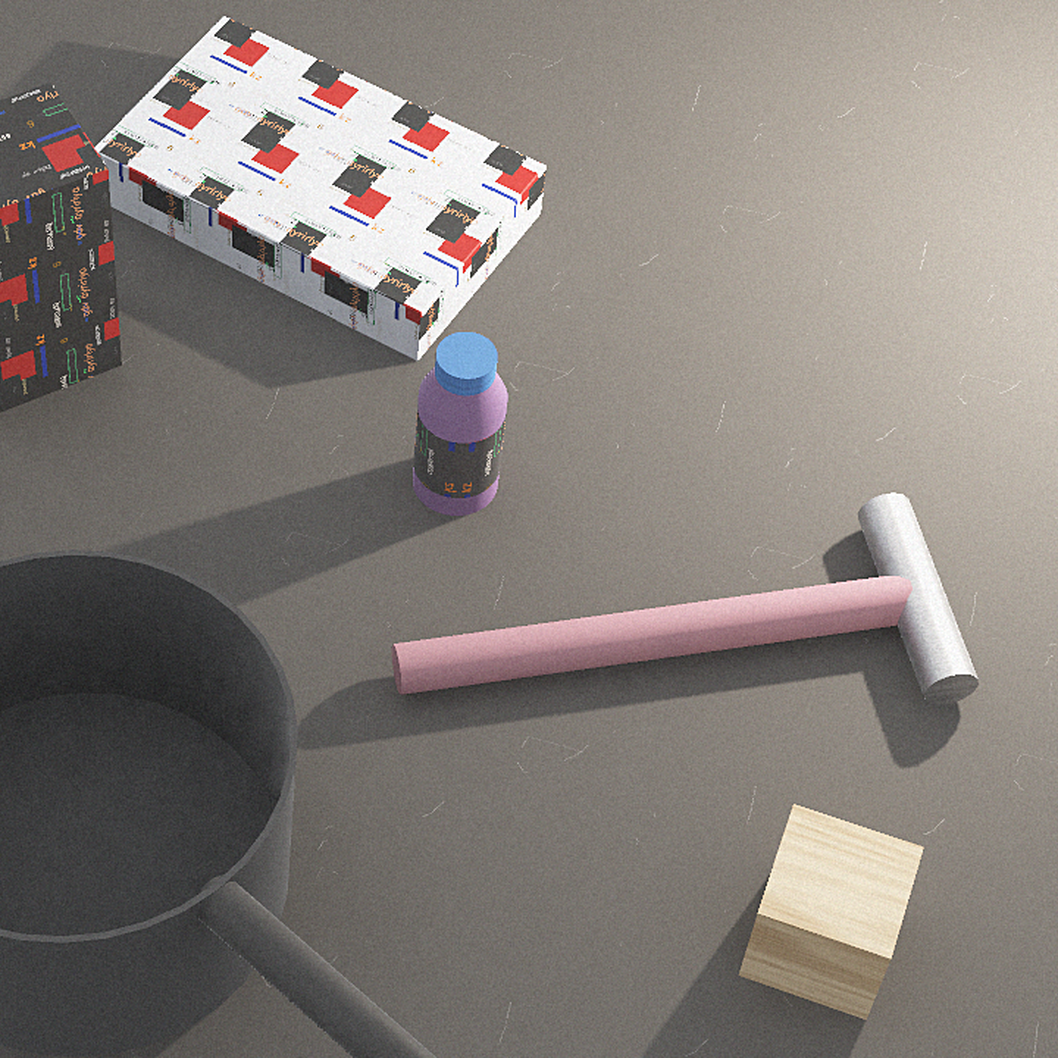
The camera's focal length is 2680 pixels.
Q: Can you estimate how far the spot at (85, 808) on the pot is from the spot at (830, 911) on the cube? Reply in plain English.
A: About 13.7 inches apart.
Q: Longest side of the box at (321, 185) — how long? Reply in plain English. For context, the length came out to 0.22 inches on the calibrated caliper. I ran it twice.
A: I think there's been a mix-up: it looks like 8.6 inches, not 0.22 inches.
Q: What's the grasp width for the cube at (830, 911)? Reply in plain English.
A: Just about 2.3 inches.
